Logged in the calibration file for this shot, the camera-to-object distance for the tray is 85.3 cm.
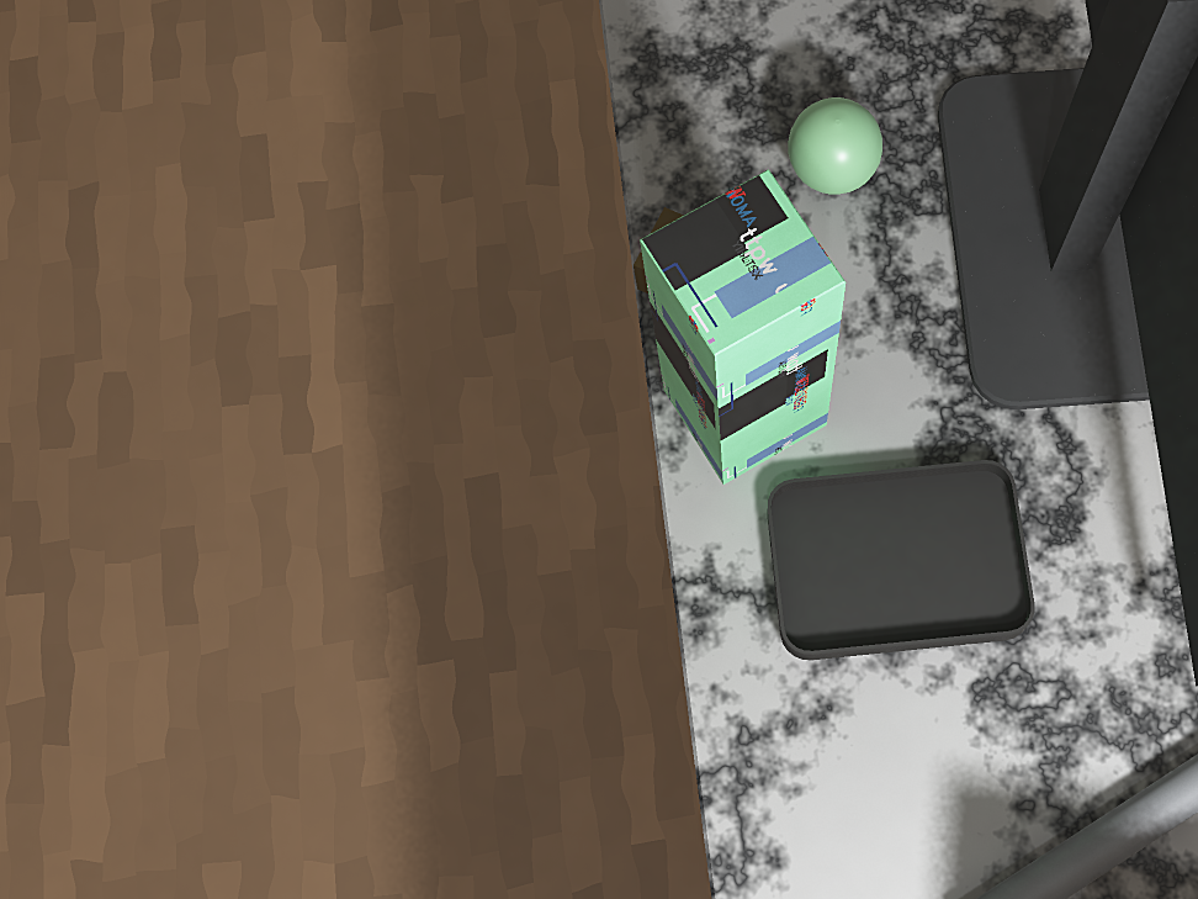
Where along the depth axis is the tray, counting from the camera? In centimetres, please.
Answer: 85.3 cm
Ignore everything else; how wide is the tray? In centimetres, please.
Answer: 14.1 cm
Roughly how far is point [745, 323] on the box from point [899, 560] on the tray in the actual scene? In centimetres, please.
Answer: 22.1 cm
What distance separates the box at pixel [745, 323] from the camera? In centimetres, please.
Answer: 68.6 cm
